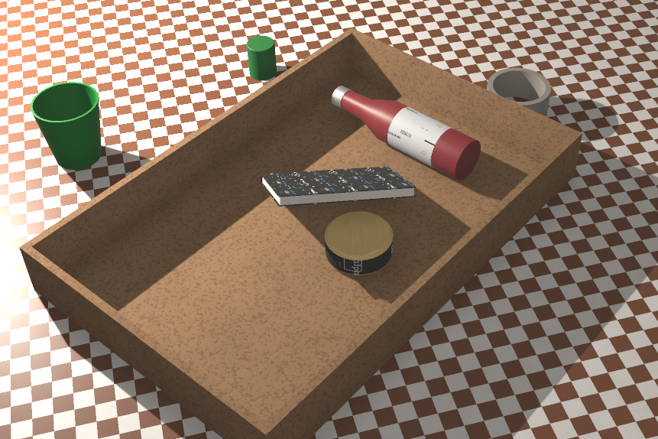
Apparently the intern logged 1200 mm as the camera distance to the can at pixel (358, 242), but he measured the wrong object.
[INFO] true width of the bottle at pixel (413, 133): 58 mm
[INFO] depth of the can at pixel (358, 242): 1184 mm
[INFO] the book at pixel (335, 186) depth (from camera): 1215 mm
